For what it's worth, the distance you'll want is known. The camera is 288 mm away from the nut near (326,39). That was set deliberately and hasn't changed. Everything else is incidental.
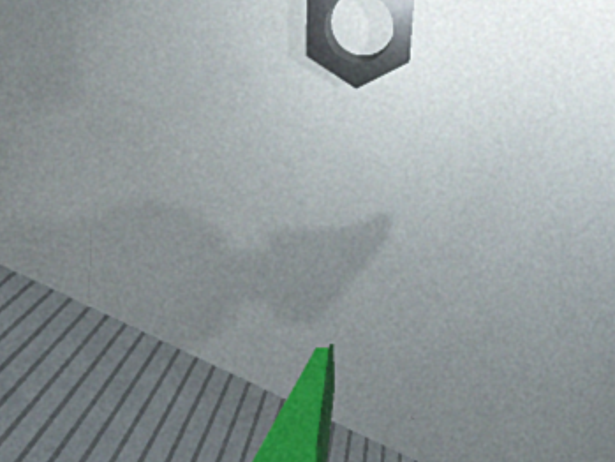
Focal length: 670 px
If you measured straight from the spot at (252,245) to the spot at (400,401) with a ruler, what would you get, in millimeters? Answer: 123 mm
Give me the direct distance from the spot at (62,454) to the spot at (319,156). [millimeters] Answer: 607 mm
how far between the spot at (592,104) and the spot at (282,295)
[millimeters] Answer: 185 mm
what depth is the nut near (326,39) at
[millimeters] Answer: 288 mm
